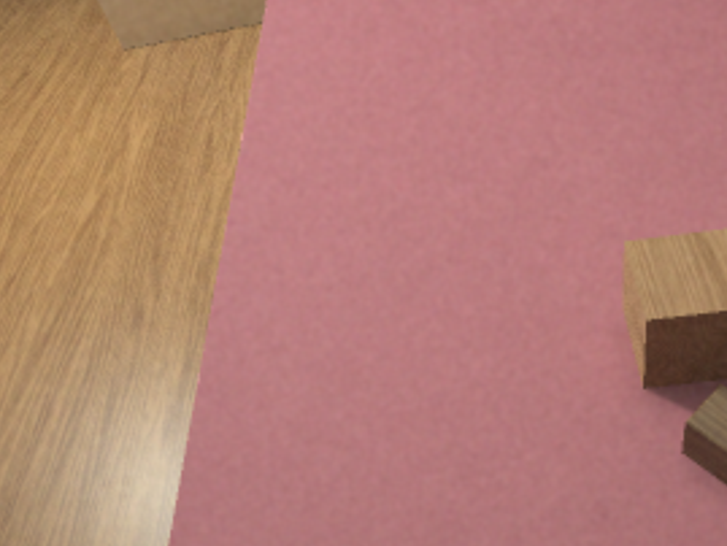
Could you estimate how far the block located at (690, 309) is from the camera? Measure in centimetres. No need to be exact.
25 cm
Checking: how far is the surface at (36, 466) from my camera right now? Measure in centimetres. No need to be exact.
124 cm
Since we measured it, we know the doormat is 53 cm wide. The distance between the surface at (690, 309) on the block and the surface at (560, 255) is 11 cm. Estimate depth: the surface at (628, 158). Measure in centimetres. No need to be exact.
41 cm
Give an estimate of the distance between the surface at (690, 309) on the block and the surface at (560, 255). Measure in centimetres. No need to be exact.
11 cm
